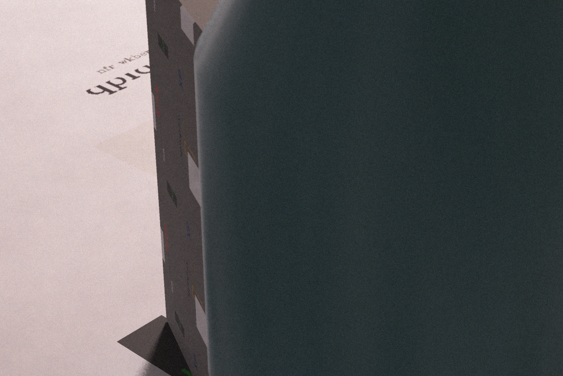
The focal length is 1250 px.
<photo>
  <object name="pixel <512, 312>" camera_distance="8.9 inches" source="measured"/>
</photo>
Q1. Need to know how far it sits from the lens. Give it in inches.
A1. 8.9 inches

